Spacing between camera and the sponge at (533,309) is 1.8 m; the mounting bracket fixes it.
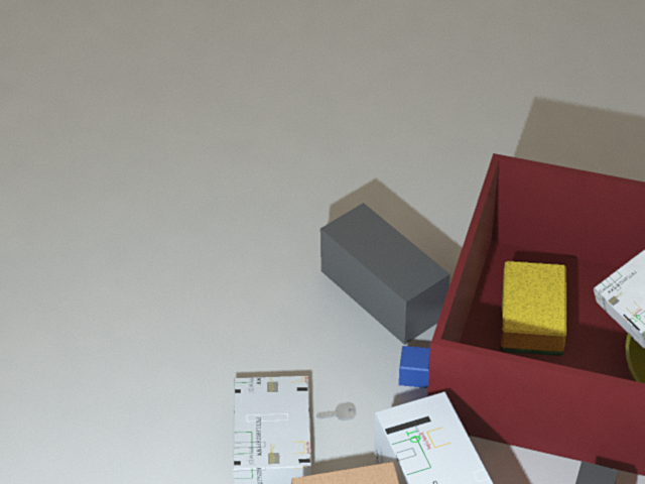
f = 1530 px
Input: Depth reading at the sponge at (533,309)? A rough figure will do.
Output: 1.8 m
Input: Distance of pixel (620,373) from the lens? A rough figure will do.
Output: Approximately 1.8 m
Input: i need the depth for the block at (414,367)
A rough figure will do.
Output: Approximately 1.8 m
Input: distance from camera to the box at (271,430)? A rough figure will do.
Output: Approximately 1.7 m
